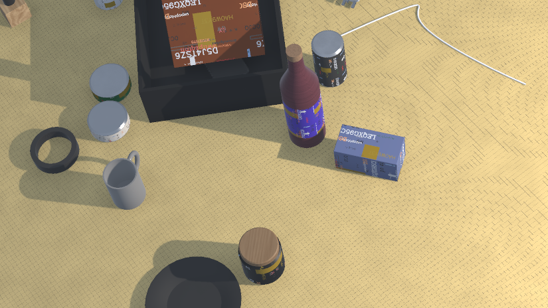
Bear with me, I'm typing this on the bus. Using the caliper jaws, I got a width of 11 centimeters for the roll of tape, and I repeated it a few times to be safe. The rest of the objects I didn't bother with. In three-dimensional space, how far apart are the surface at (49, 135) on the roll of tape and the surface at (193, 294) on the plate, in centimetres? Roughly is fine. 55 centimeters
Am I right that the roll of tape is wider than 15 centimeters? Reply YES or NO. NO
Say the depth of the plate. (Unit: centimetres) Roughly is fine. 282 centimeters
